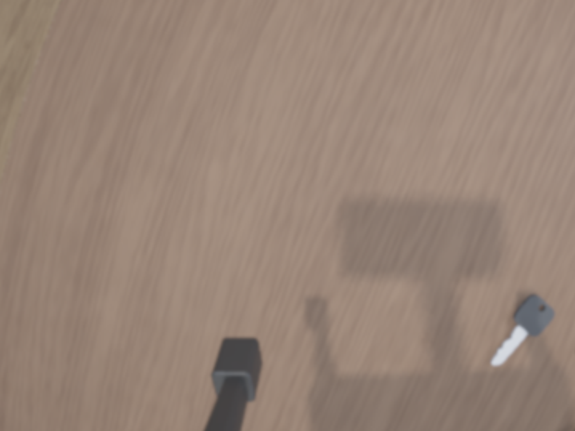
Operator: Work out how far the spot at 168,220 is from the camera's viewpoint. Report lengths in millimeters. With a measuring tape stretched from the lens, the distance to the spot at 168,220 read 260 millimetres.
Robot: 260 millimetres
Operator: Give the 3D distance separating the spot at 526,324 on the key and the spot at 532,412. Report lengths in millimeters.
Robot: About 55 millimetres
